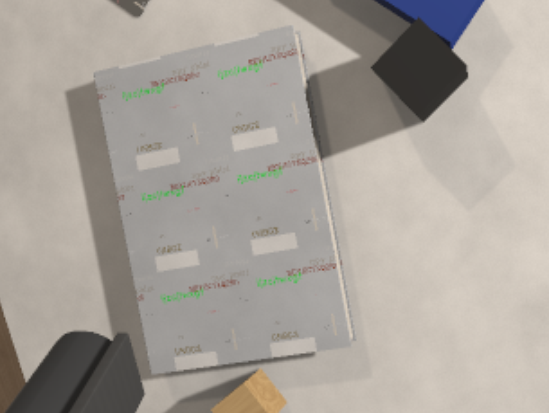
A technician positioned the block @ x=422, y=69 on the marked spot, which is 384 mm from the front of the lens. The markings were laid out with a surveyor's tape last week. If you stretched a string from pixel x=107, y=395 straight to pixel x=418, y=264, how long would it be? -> 327 mm
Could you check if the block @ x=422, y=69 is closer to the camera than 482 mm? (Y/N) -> Y
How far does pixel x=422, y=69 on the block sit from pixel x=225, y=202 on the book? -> 184 mm
